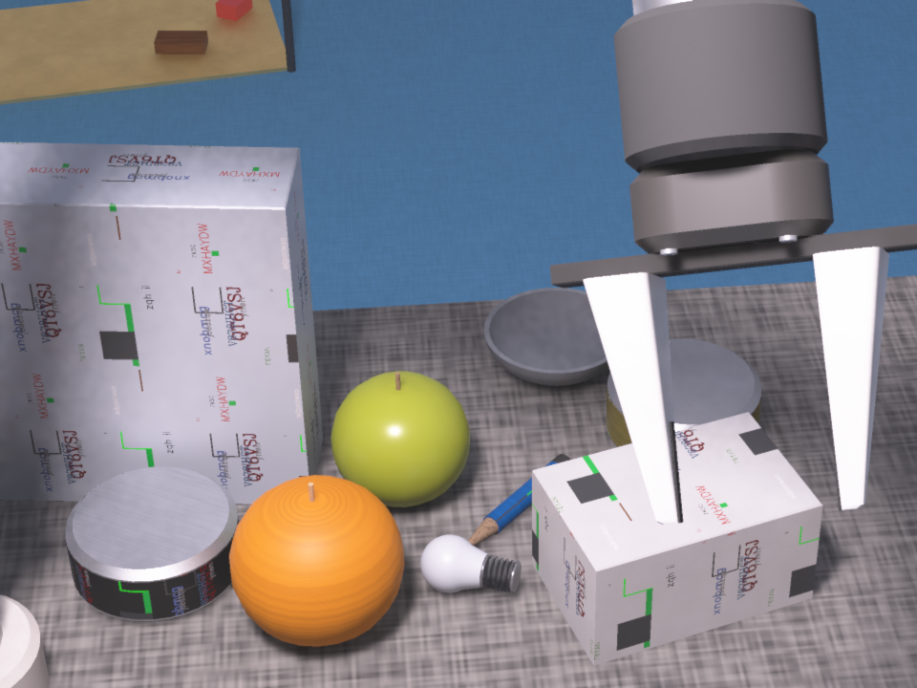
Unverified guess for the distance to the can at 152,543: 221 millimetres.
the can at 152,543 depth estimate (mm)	985
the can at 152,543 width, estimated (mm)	81
